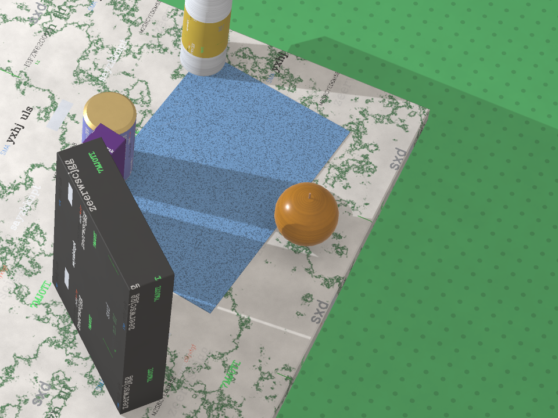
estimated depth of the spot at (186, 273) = 3.79 m
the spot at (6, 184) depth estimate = 3.84 m
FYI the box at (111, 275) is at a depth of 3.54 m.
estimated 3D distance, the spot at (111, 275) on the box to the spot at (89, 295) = 0.14 m
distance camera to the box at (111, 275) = 3.54 m
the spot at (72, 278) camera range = 3.72 m
